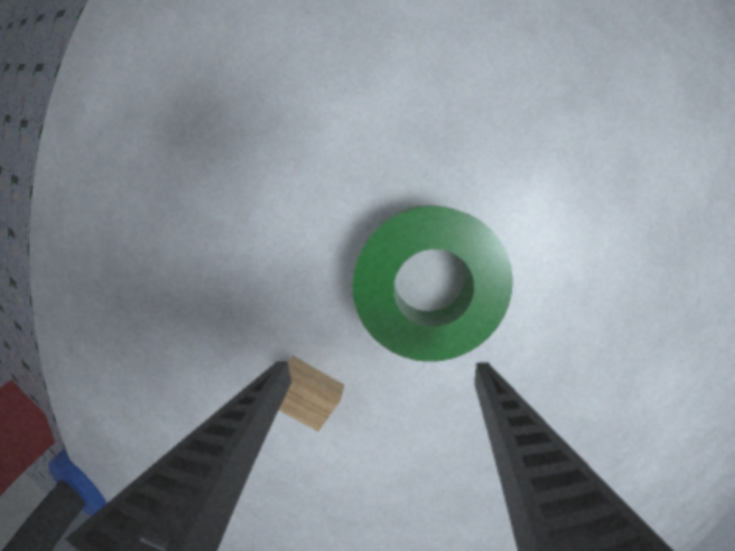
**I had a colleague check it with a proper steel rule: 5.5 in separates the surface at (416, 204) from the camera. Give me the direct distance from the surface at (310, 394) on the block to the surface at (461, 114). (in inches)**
Approximately 5.8 in.

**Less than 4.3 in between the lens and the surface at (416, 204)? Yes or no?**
No.

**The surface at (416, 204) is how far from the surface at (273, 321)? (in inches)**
Approximately 3.5 in.

